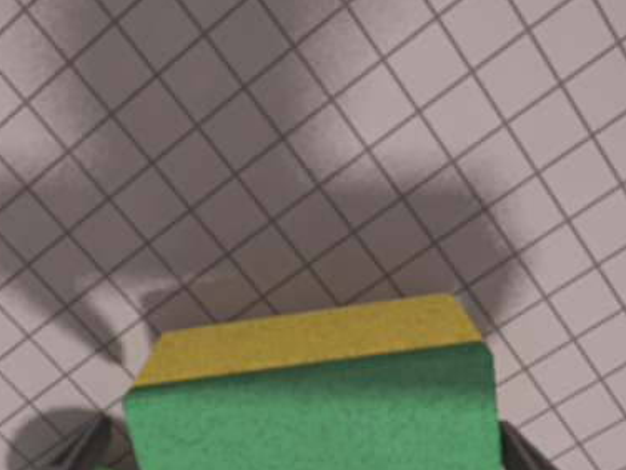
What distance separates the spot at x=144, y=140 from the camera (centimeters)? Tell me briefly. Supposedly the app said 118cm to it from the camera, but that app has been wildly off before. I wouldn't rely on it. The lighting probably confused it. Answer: About 15.3cm from the camera.
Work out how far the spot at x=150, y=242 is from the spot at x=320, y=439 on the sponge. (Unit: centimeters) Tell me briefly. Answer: Just about 7.7cm.
